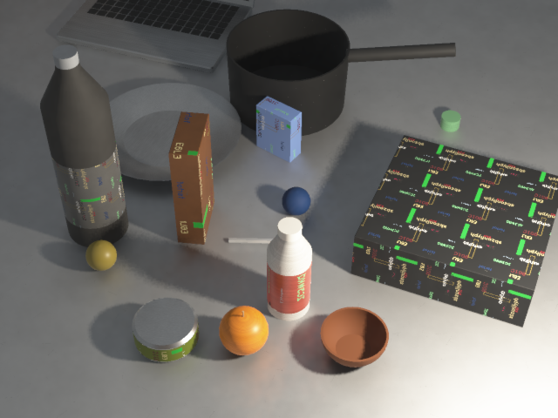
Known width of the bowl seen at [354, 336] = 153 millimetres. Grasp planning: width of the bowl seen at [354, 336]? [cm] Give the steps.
Real span ≈ 15.3 cm (given)
Answer: 15.3 cm
